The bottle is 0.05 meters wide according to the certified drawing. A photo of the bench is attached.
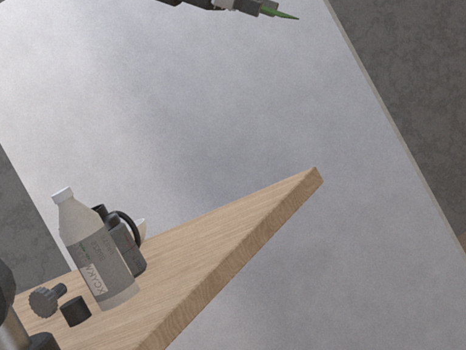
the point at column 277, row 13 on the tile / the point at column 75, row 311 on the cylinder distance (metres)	0.42
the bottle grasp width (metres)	0.05
